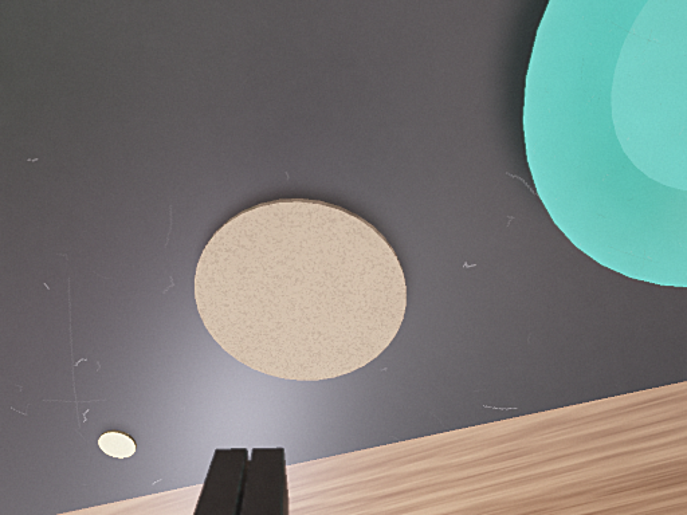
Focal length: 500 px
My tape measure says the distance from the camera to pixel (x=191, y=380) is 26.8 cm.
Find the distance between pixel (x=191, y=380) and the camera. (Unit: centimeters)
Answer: 26.8 cm.
